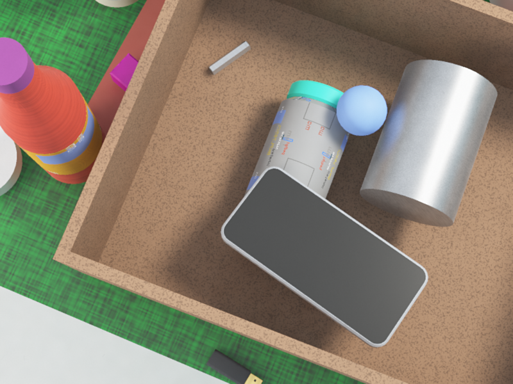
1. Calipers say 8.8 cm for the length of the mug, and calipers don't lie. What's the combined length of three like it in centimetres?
It works out to 26.4 centimeters.
